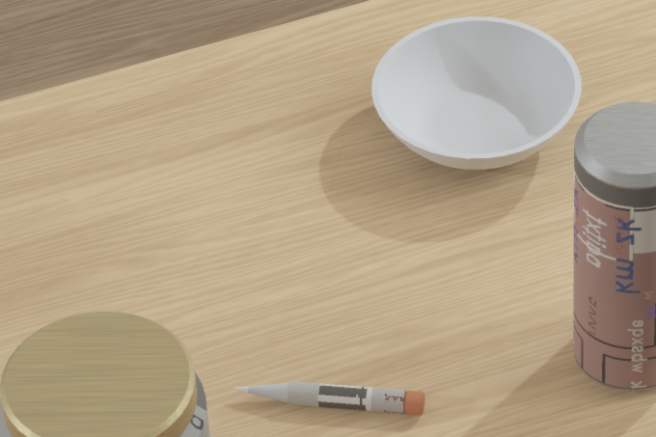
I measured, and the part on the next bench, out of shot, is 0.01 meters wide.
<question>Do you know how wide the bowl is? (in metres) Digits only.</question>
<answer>0.1</answer>
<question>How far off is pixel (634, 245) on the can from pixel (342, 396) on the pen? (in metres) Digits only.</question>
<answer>0.15</answer>
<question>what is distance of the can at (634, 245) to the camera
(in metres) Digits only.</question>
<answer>1.54</answer>
